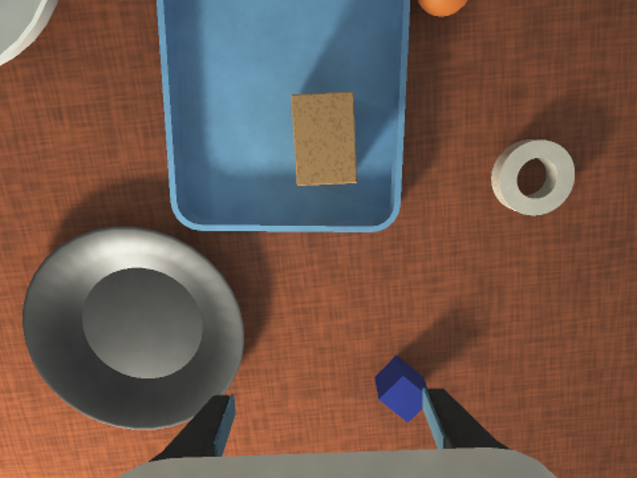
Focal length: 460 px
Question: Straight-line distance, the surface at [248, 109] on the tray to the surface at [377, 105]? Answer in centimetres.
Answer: 10.1 centimetres

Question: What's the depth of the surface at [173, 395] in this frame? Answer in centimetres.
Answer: 41.4 centimetres

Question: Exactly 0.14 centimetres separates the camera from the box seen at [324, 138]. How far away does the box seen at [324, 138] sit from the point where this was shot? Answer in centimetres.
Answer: That 0.14 centimetres doesn't fit this picture. I'd estimate 31.3 centimetres.

